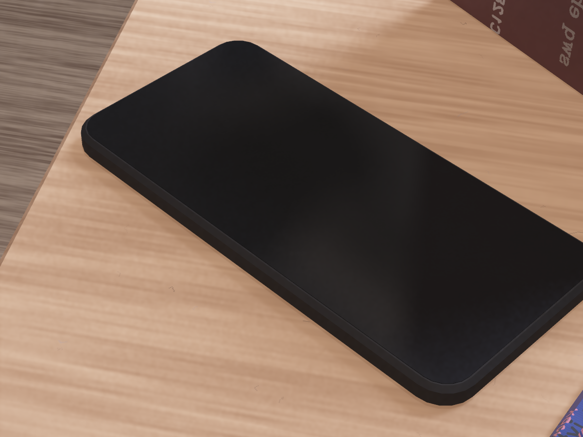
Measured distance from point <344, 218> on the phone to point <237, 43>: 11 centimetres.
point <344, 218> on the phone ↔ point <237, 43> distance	11 centimetres
